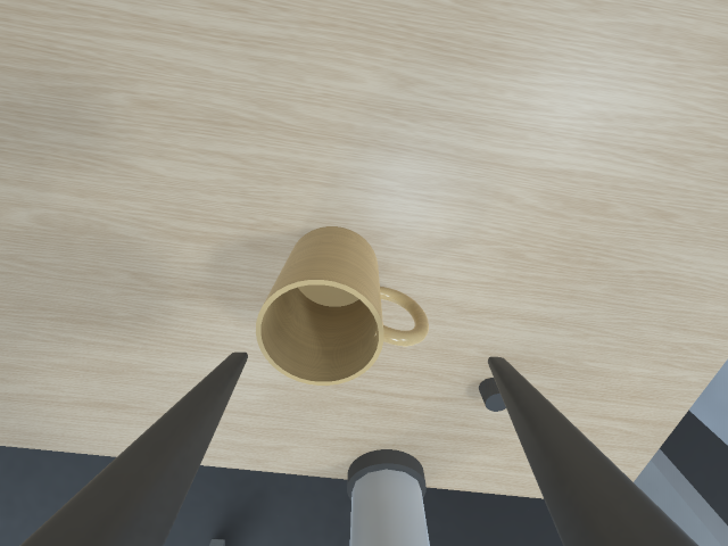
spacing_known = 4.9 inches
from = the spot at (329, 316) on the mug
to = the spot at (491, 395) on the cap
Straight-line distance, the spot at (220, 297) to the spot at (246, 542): 63.8 inches.
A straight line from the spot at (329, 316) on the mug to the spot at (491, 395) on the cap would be 4.9 inches long.
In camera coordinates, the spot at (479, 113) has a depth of 6.7 inches.
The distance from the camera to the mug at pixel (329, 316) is 8 inches.
